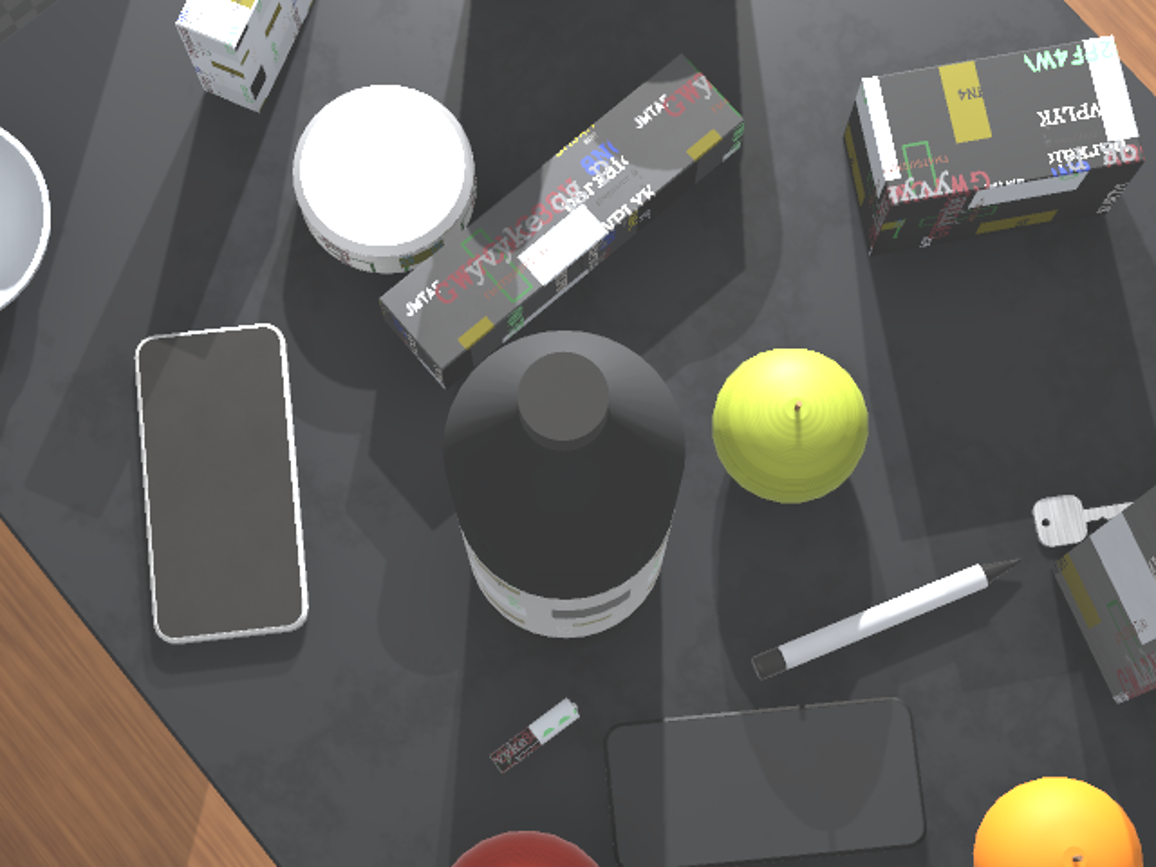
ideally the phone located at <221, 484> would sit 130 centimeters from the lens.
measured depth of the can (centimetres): 102.5
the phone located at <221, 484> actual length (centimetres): 14.6
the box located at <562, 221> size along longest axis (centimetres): 18.8
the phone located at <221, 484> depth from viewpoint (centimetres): 102
